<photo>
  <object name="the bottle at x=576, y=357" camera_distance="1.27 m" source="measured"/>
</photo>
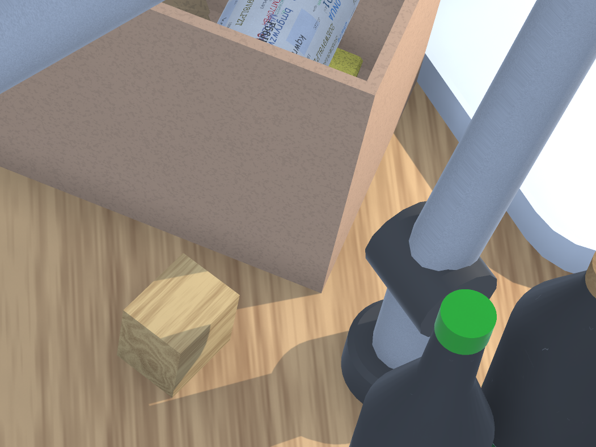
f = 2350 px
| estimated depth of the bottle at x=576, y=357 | 1.27 m |
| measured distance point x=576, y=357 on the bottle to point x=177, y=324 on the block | 0.31 m |
